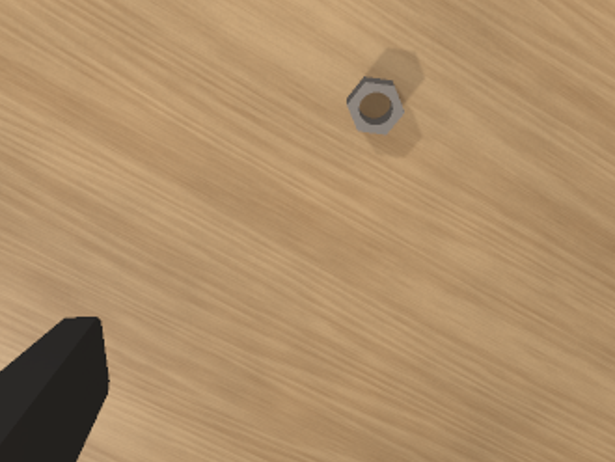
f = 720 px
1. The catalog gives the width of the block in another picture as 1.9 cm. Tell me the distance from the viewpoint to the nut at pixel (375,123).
18.2 cm, roughly.
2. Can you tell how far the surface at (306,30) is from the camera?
About 17.9 cm.
